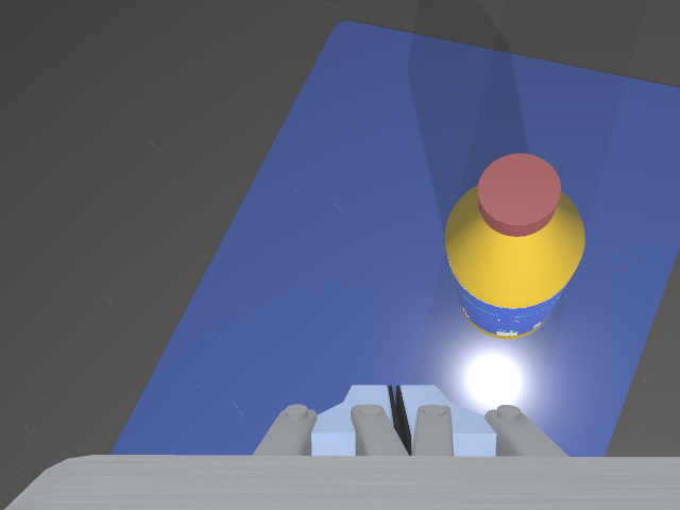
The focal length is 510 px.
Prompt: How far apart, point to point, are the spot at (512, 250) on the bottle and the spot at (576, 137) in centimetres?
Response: ~21.3 cm

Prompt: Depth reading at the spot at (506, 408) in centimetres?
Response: ~10.2 cm

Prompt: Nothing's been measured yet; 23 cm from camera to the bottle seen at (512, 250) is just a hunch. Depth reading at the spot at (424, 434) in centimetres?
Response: ~9.3 cm

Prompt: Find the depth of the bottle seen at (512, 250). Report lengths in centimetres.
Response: ~21.2 cm

